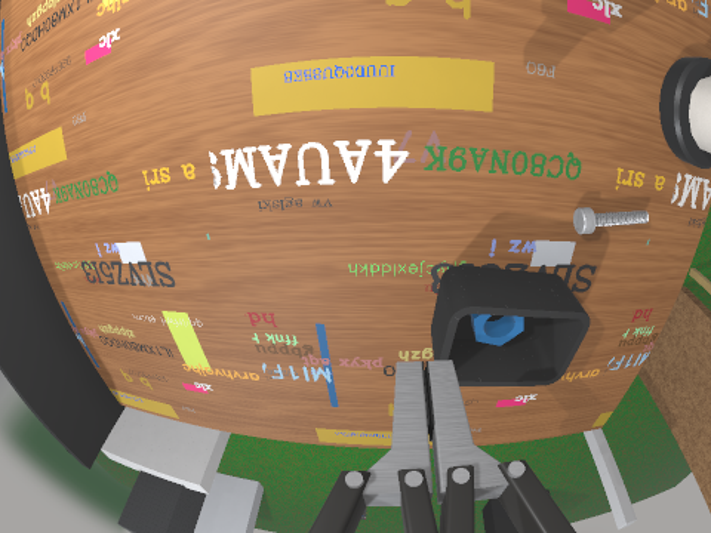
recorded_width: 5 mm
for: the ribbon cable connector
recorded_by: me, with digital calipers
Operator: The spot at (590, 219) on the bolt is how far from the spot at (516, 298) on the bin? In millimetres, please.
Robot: 77
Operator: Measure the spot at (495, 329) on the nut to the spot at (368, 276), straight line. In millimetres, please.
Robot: 110
